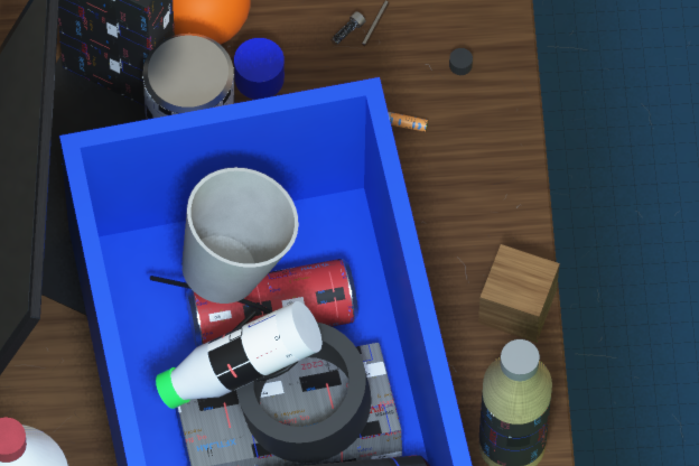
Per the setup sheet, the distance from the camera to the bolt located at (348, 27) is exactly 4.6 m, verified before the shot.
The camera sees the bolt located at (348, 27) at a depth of 4.6 m.
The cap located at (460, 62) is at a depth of 4.6 m.
